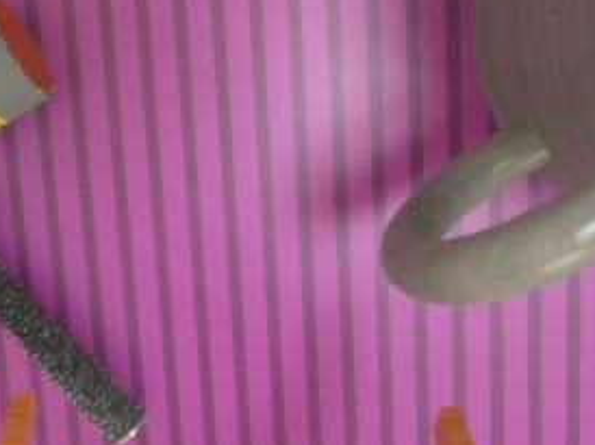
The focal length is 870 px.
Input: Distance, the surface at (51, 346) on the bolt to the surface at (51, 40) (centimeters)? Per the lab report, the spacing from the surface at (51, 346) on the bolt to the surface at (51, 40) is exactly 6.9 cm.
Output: 6.9 cm.
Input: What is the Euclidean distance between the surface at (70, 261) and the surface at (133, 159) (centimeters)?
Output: 2.9 cm.
